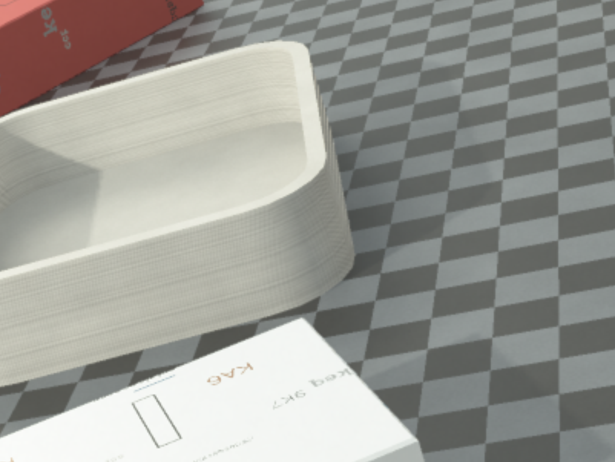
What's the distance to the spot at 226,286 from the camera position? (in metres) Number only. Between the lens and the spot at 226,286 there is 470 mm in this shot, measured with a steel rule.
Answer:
0.47
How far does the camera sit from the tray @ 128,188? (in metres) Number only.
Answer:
0.587
